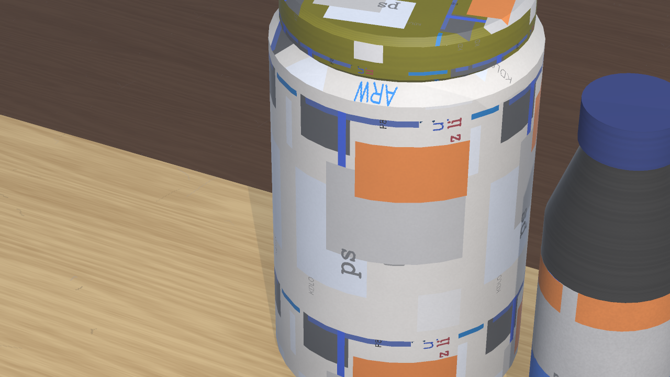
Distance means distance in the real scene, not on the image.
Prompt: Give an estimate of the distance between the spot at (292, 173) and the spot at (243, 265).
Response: ~4.5 in

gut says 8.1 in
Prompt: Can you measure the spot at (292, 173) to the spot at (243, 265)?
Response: ~4.5 in

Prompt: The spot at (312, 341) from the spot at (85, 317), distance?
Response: ~3.8 in

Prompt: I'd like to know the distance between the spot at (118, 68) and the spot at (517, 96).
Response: ~73.8 in

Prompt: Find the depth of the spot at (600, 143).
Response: ~18.1 in

